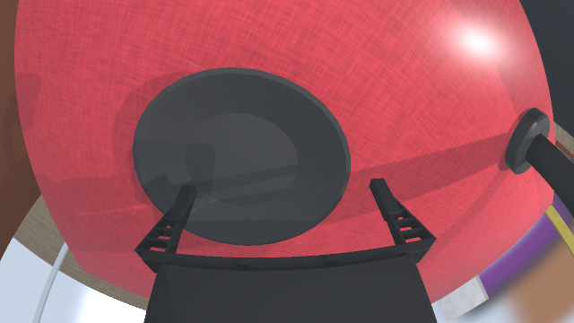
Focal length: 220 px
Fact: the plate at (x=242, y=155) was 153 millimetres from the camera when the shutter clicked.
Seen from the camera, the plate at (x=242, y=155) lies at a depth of 153 millimetres.
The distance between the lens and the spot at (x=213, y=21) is 102 millimetres.
